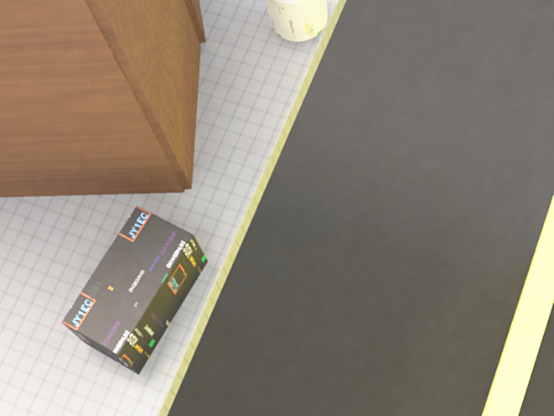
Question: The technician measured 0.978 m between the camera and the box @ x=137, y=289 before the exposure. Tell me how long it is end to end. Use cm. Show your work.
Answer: Distance from the camera = 97.8 cm (your figure)
Edges: (98, 350), (174, 226)
Size in pixels = √((174 - 98)² + (350 - 226)²) = 145 px
Focal length ≈ 980 px
Real size = distance from the camera × size in pixels / focal length = 97.8 × 145 / 980 = 14.5 cm
